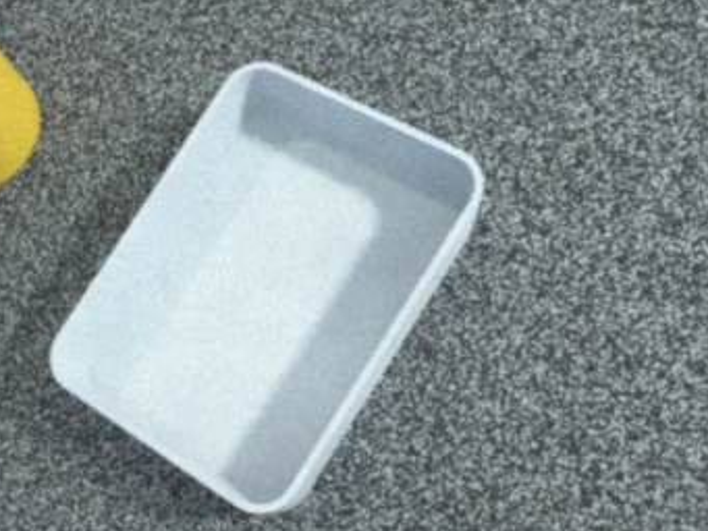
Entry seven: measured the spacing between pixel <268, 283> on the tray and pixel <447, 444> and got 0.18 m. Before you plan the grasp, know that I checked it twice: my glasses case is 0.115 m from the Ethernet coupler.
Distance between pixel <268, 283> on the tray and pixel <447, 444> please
0.18 m.

